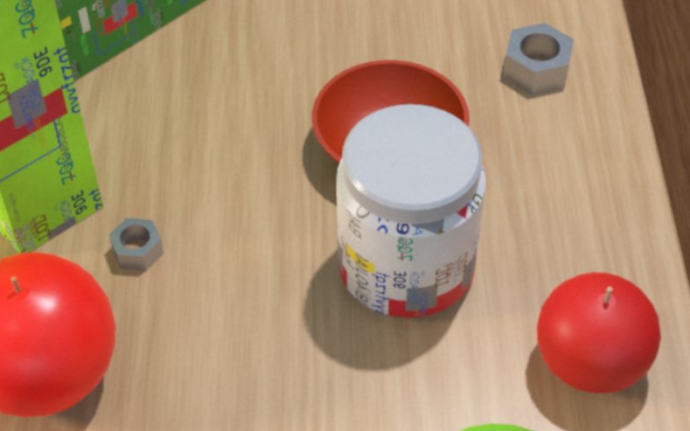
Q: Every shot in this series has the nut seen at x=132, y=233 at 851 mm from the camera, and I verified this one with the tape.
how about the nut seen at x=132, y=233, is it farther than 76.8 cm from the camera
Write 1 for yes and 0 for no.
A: 1
